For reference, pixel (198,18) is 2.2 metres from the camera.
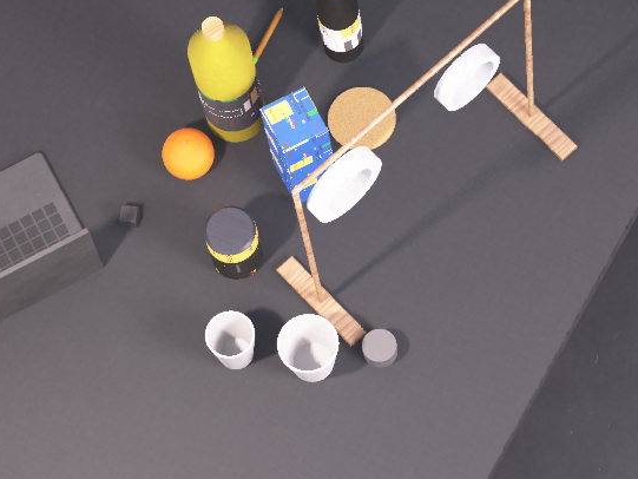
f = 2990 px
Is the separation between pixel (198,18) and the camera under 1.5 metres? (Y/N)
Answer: N
